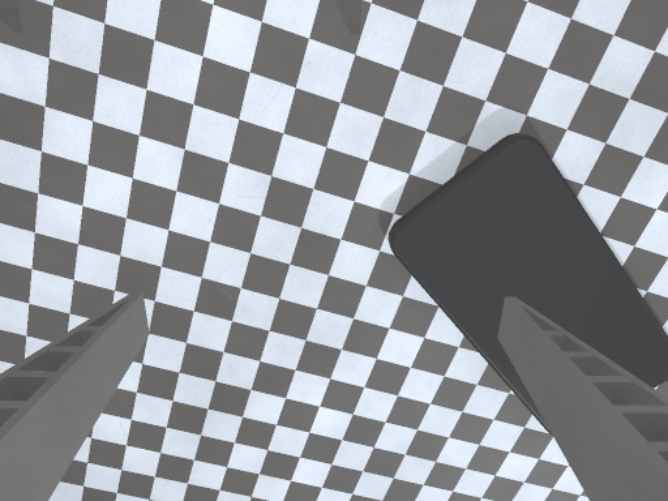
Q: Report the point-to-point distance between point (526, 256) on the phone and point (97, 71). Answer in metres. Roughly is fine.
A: about 0.18 m
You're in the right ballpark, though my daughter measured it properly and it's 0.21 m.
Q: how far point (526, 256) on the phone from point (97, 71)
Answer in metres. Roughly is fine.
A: 0.21 m
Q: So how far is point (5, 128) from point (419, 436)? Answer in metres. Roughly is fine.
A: about 0.27 m
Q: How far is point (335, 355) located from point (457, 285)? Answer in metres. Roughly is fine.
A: about 0.08 m
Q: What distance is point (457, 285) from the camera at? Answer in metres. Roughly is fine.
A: about 0.22 m
